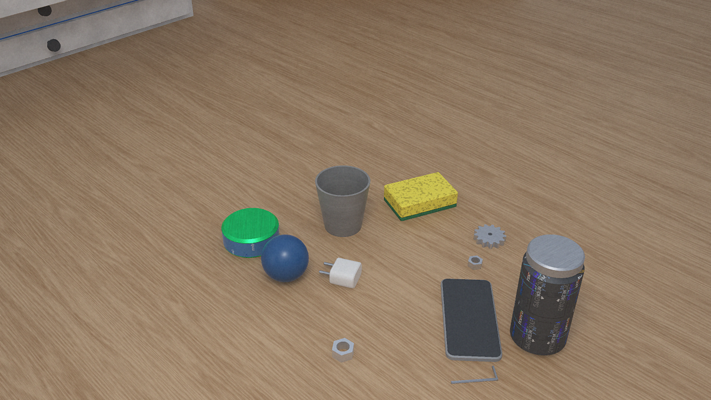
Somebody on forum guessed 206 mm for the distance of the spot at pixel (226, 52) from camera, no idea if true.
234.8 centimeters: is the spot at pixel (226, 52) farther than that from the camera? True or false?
false
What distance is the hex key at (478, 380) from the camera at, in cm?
86.3 centimeters
